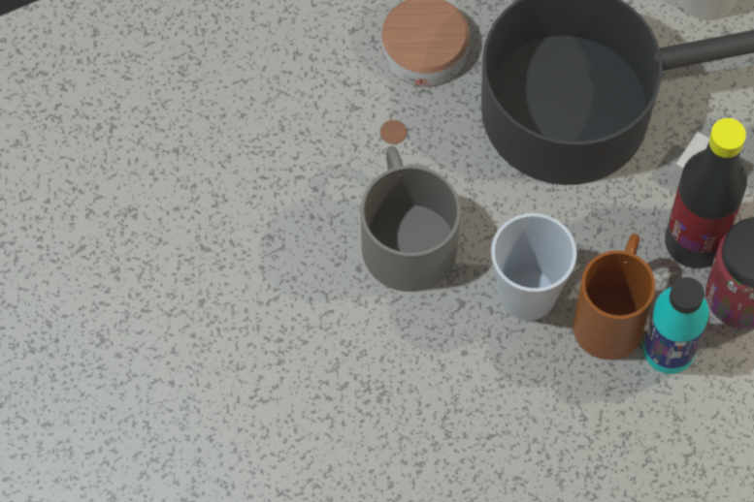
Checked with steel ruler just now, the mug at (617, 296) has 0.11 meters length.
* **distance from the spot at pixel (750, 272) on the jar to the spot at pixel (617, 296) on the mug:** 0.15 meters
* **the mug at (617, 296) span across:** 0.06 meters
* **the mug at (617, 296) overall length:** 0.11 meters
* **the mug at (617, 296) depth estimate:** 2.04 meters
